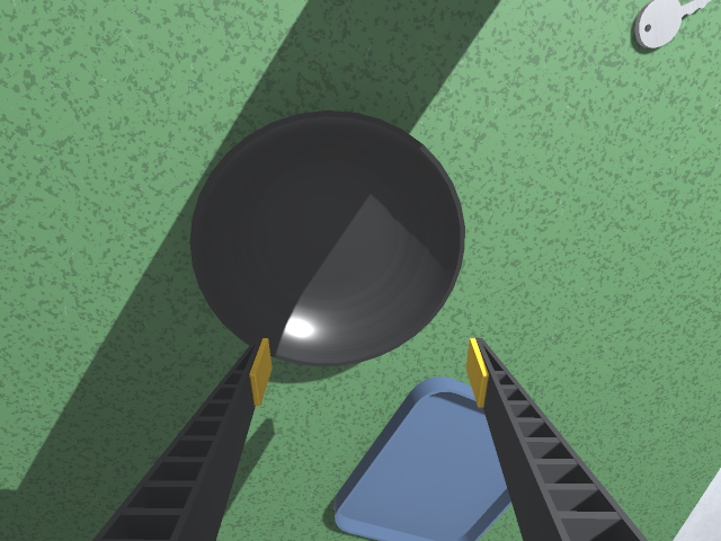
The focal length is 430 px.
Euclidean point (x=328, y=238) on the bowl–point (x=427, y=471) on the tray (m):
0.244
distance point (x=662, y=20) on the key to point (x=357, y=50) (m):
0.181
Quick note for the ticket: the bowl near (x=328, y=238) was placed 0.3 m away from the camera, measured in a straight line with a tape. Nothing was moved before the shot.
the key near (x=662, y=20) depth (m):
0.268
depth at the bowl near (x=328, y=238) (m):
0.3
